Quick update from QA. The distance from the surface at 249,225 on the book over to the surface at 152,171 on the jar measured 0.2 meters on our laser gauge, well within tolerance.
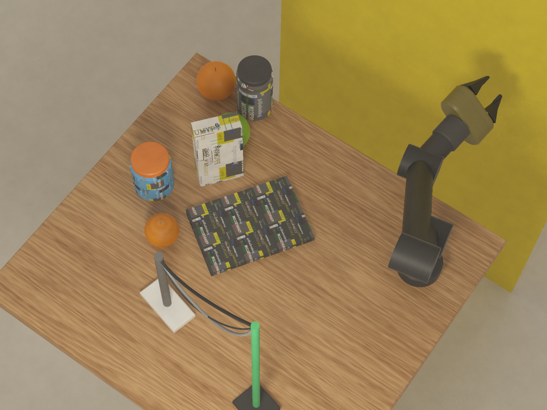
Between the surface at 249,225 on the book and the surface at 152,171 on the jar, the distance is 0.2 meters.
